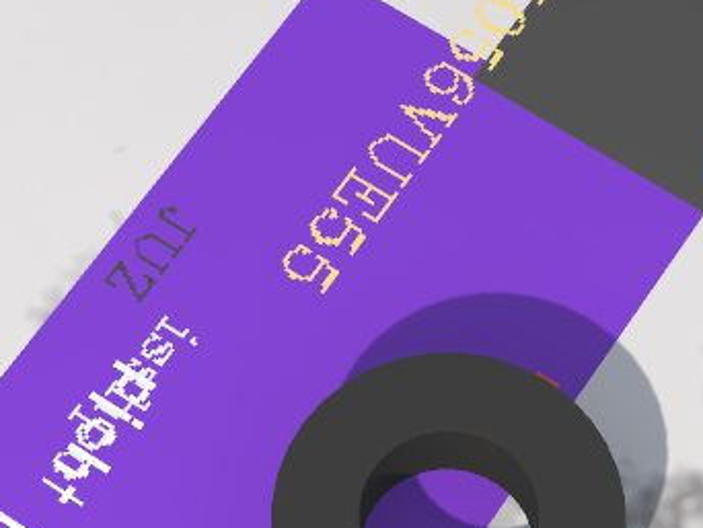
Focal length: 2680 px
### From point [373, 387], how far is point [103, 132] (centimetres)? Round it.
As the crow flies, point [373, 387] to point [103, 132] is 8 cm.

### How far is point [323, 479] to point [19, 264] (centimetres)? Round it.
The distance from point [323, 479] to point [19, 264] is 8 cm.

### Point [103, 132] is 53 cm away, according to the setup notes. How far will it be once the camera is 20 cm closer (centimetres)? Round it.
That would be 33 cm.

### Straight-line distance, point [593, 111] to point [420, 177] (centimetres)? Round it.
The direct distance between point [593, 111] and point [420, 177] works out to 4 cm.

